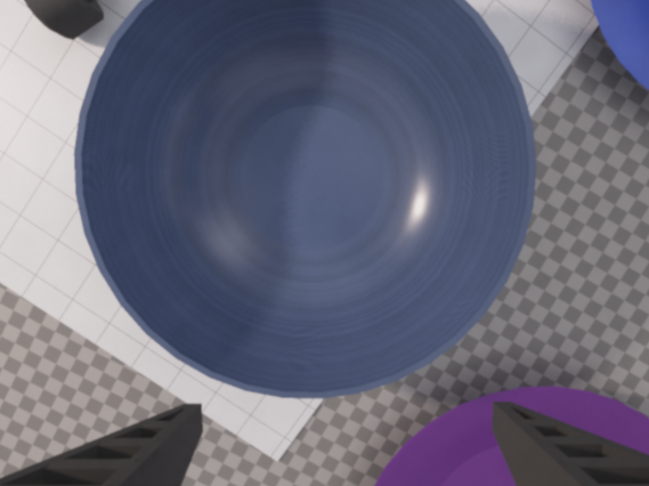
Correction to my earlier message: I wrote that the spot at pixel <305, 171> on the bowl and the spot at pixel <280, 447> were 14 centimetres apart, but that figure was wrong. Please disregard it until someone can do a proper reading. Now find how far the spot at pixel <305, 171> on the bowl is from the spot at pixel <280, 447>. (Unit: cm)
Around 16.1 centimetres
